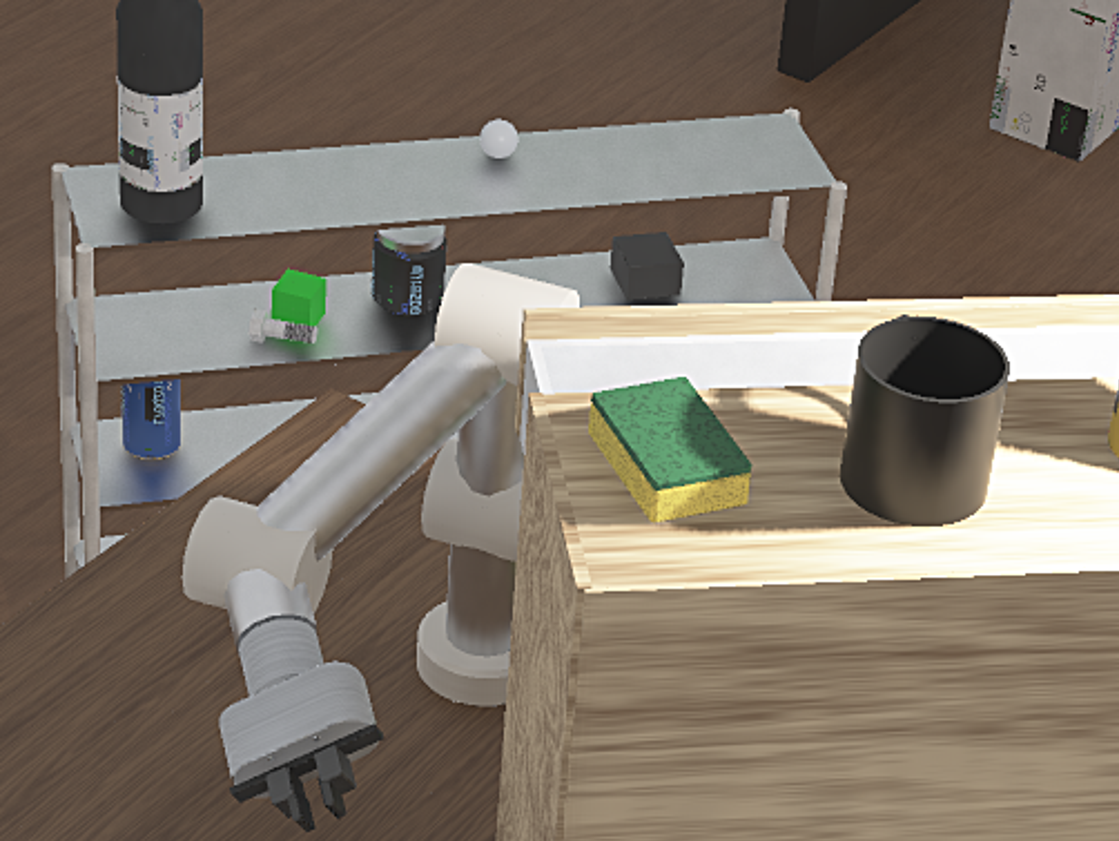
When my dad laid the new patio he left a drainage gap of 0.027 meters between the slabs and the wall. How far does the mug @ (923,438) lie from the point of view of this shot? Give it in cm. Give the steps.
Actual size ≈ 12.8 cm
Edges: (904, 522), (941, 320)
Size in pixels = √((941 − 904)² + (522 − 320)²) = 205 px
Focal length ≈ 3180 px
Distance from the camera = focal length × actual size / size in pixels = 3180 × 12.8 / 205 = 198.6 cm
